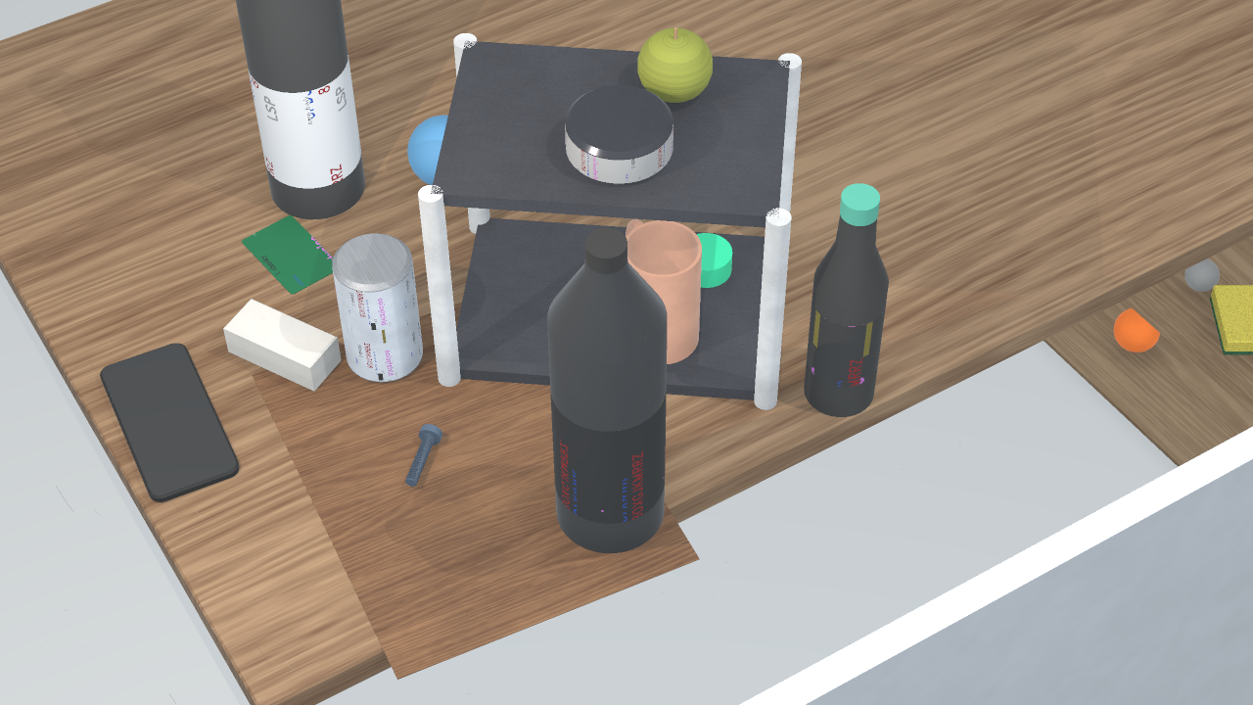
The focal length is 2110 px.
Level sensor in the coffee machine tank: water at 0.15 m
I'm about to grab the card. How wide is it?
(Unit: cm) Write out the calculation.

Distance from the camera ≈ 190.6 cm
Edge pixels: (270, 272), (310, 234)
Size in the image = √((310 - 270)² + (272 - 234)²) = 55 px
Actual size = distance from the camera · size in the image / focal length = 190.6 · 55 / 2110 = 5.0 cm
